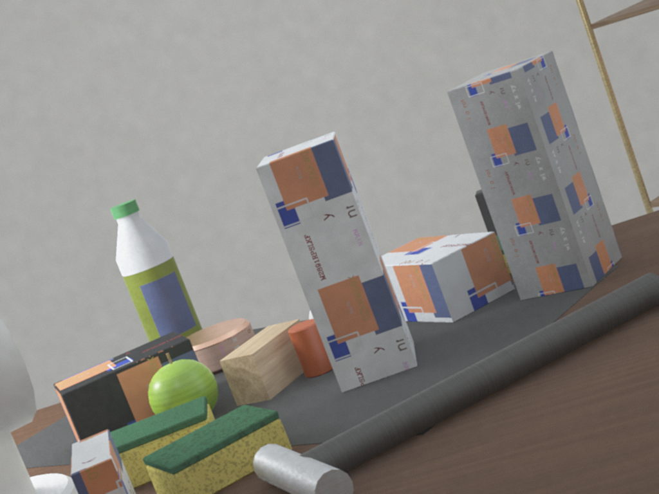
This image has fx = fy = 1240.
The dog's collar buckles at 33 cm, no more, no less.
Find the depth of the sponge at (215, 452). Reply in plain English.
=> The sponge at (215, 452) has a depth from the camera of 90.3 cm.
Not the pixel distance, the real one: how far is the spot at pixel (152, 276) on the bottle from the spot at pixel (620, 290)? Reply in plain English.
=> A string stretched from the spot at pixel (152, 276) on the bottle to the spot at pixel (620, 290) would measure 60.2 cm.
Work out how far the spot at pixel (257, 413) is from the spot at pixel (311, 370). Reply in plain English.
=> The segment joining the spot at pixel (257, 413) and the spot at pixel (311, 370) has a length of 17.7 cm.
